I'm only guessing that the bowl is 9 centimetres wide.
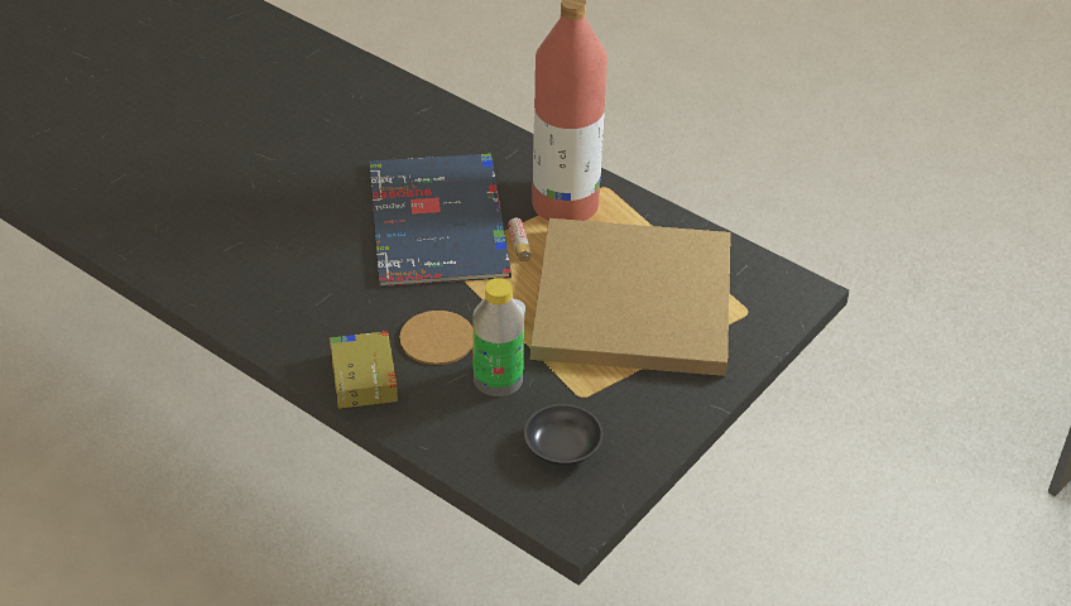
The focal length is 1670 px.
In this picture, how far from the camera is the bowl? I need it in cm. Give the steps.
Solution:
Physical size: about 8.8 cm
Endpoints: (524, 434), (603, 434)
Apparent size = 603 - 524 = 79 px
Depth = focal length * physical size / apparent size = 1670 * 8.8 / 79 = 186.0 cm
